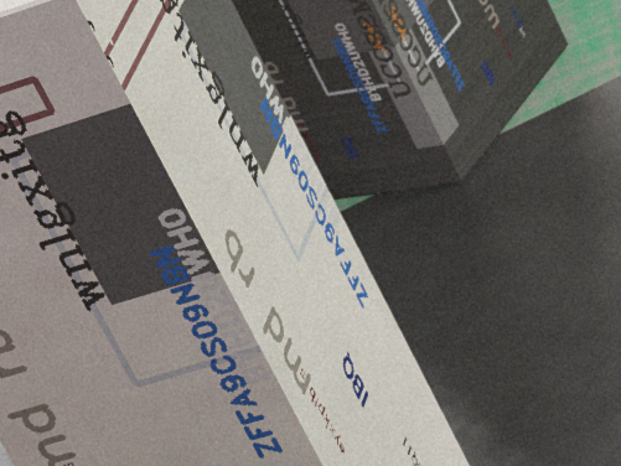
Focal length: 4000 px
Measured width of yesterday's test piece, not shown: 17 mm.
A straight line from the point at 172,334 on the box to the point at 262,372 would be 20 mm long.
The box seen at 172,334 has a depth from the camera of 831 mm.
